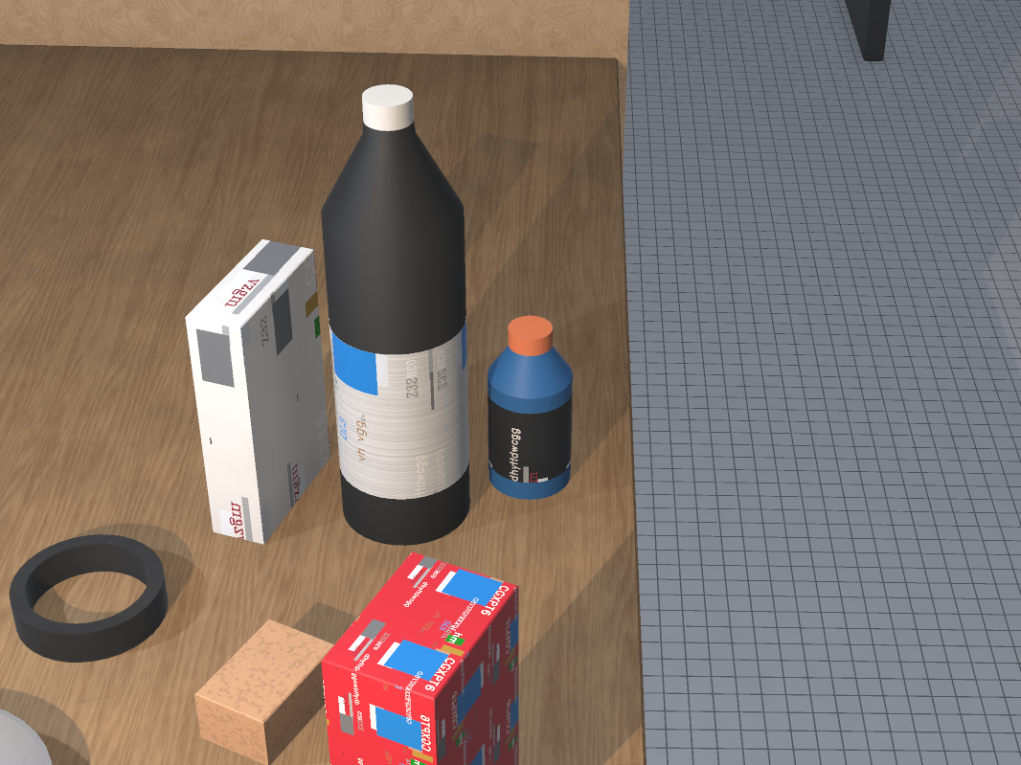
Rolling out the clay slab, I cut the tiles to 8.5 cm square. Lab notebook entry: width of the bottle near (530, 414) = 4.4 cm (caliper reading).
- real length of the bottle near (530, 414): 10.2 cm
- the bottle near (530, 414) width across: 4.4 cm
